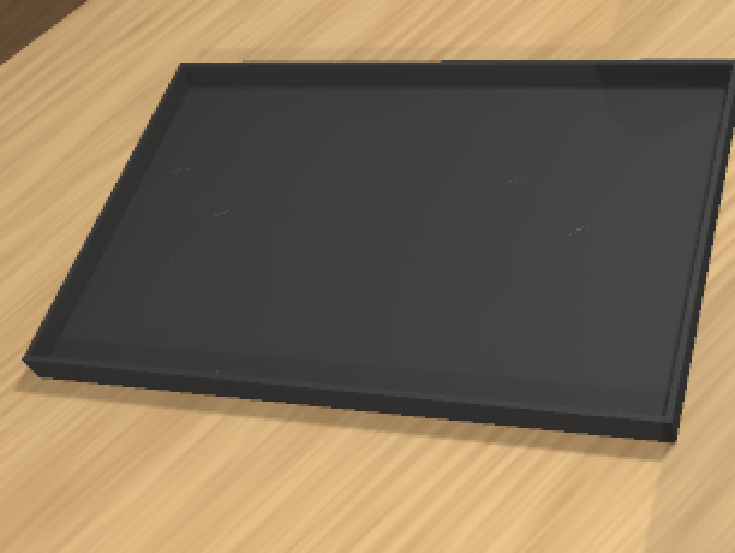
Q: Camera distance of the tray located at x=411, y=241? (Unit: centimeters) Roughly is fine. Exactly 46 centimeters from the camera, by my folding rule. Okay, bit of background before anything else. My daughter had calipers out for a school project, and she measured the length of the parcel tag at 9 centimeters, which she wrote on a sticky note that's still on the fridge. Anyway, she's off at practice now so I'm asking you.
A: 46 centimeters.
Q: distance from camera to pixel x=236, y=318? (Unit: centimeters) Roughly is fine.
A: 46 centimeters.
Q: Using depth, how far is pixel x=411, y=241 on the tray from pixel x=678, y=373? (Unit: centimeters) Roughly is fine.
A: 13 centimeters.
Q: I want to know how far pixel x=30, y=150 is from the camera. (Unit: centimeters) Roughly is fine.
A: 57 centimeters.
